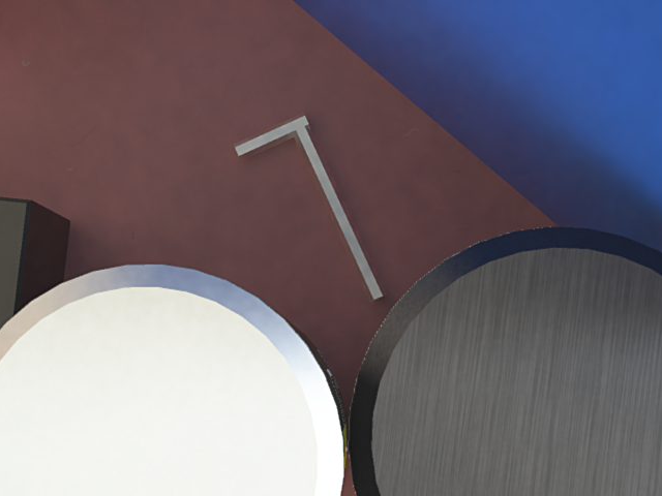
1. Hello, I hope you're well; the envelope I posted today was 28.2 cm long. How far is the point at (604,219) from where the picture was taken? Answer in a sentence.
The camera is separated from the point at (604,219) by 35.5 cm.
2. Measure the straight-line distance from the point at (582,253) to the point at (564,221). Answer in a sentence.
From the point at (582,253) to the point at (564,221) it is 10 cm.
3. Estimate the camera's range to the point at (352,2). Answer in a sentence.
Relative to the camera, the point at (352,2) sits at a depth of 35.6 cm.
